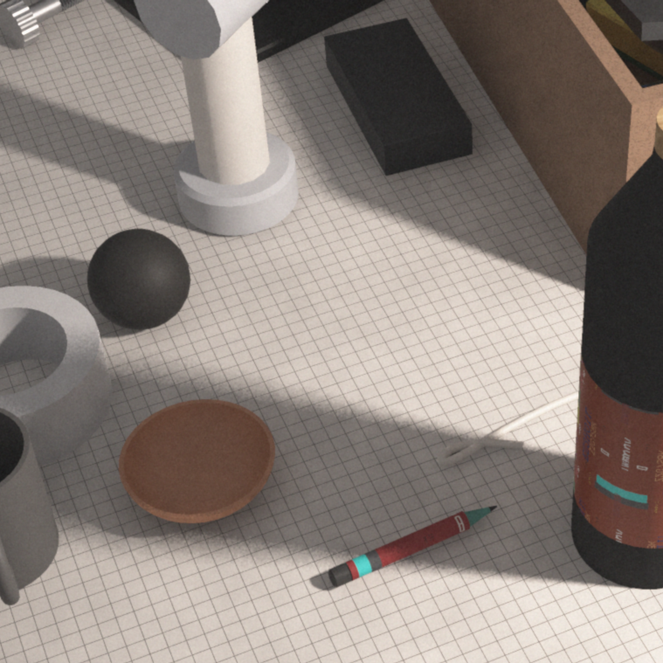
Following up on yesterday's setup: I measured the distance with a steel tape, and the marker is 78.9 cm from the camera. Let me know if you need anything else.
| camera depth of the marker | 78.9 cm |
